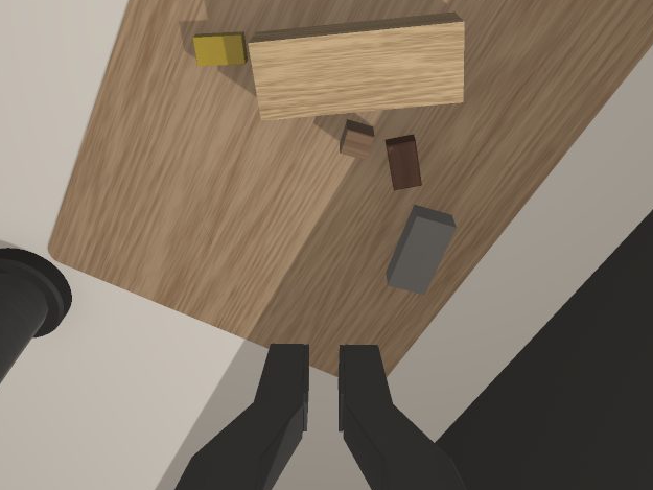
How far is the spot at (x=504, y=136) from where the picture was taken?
17.7 inches
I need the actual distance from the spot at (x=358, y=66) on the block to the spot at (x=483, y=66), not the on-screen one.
4 inches
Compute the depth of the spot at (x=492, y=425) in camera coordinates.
36.5 inches
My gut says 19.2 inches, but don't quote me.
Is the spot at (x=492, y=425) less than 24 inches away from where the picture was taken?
no
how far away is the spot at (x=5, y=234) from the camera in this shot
20.1 inches
